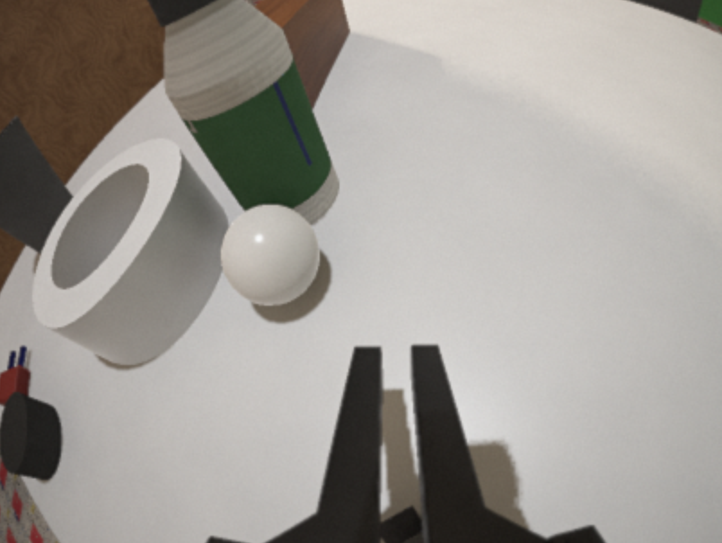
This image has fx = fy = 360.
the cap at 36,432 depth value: 13 cm
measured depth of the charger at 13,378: 16 cm
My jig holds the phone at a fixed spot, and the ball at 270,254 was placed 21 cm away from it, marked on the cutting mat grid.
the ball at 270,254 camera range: 21 cm
